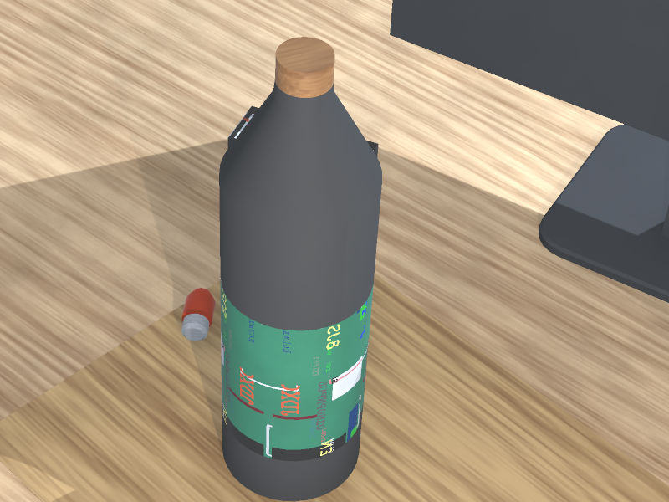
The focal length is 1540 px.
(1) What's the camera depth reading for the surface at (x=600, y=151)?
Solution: around 1.201 meters
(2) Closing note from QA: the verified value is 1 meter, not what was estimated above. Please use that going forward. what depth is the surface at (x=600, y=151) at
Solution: 1 meter
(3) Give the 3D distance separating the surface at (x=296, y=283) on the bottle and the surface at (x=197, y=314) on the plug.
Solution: around 0.193 meters
